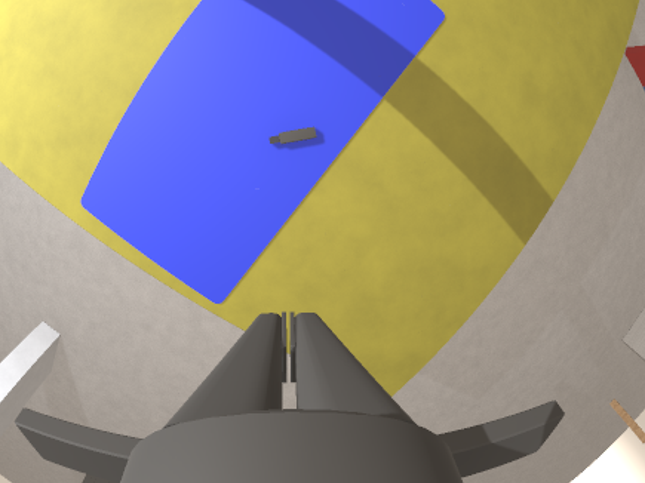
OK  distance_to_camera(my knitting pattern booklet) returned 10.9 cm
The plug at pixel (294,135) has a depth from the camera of 36.2 cm.
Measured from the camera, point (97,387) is 123.9 cm away.
